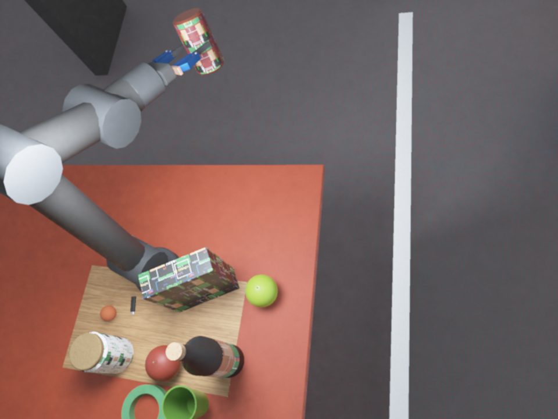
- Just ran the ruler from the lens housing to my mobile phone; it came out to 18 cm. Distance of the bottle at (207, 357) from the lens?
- about 87.4 cm
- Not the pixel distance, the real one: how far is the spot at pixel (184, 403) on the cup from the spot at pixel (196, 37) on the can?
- about 80.7 cm
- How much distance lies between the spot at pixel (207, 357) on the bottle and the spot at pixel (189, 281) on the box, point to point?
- about 17 cm
